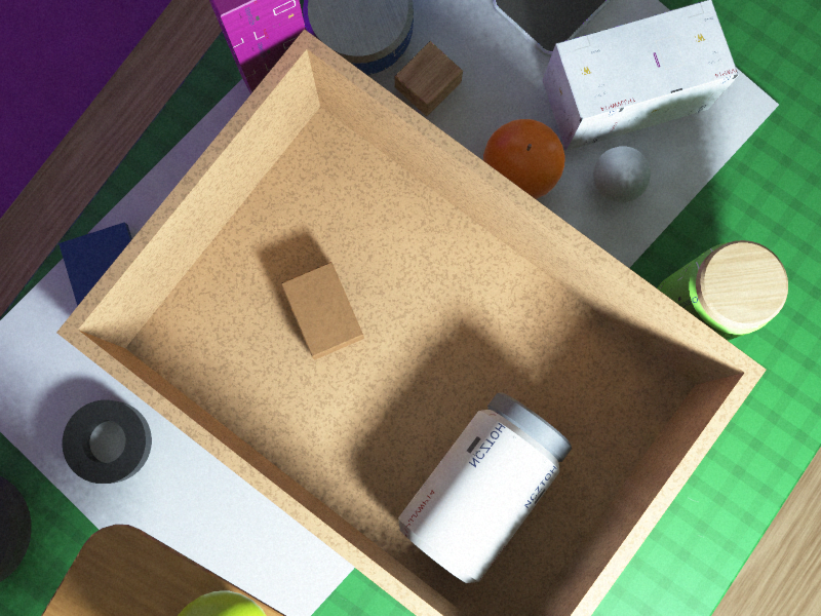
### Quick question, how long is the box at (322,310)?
0.062 m

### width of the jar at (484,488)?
0.07 m

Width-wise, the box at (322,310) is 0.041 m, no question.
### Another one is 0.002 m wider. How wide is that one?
0.043 m

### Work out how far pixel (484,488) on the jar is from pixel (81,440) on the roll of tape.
0.293 m

